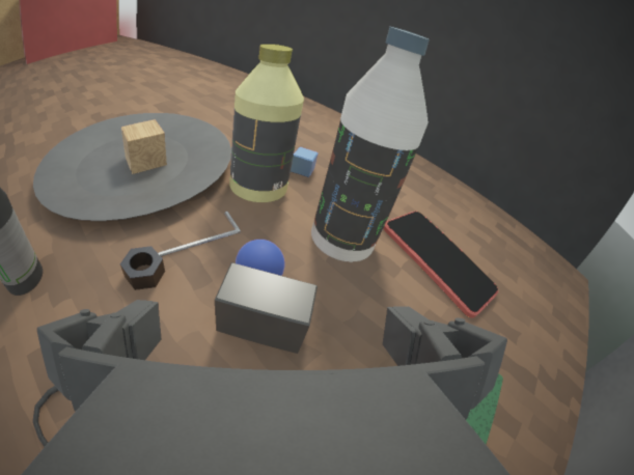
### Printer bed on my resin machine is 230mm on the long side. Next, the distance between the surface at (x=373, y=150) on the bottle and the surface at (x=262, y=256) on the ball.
about 114mm

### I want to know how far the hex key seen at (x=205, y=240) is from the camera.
about 277mm

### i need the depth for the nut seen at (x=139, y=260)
about 237mm

